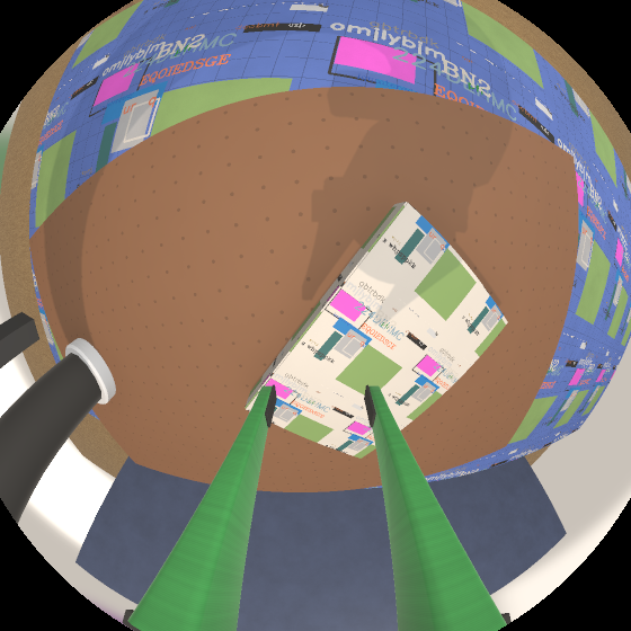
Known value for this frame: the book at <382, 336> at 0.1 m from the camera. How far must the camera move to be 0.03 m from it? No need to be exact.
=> 0.07 m.
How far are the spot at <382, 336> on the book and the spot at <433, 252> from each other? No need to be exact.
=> About 0.04 m.
